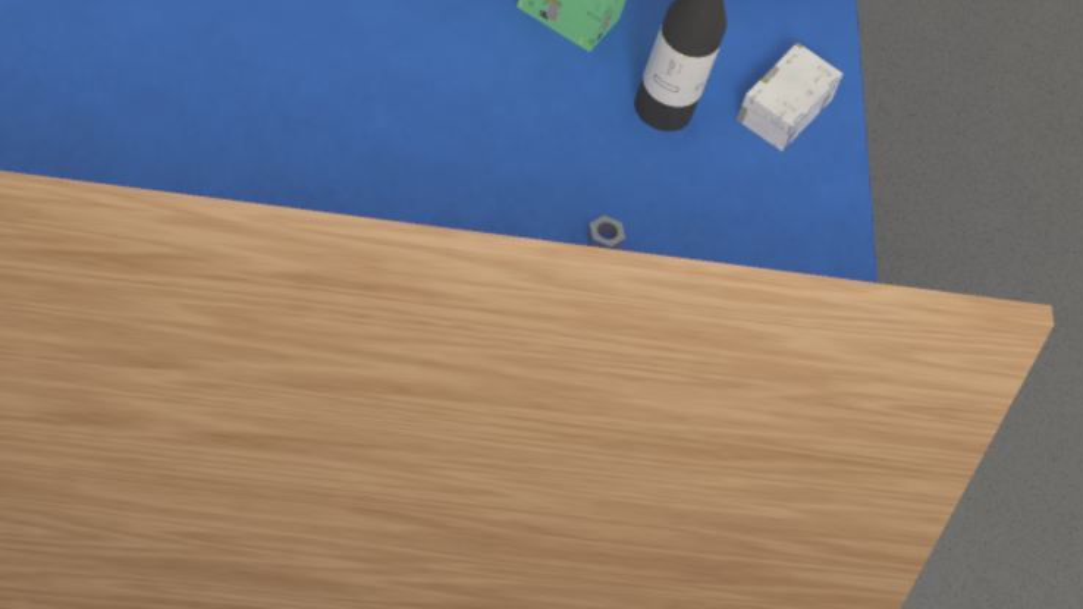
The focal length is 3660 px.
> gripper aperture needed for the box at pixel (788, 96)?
Probably around 0.06m.
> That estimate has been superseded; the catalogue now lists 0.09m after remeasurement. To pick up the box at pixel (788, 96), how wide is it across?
That's given as 0.09m.
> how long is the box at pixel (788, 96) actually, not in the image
It's 0.14m long.
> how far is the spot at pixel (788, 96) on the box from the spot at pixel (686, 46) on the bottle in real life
It comes to 0.22m.
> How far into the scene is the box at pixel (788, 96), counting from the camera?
5.06m.
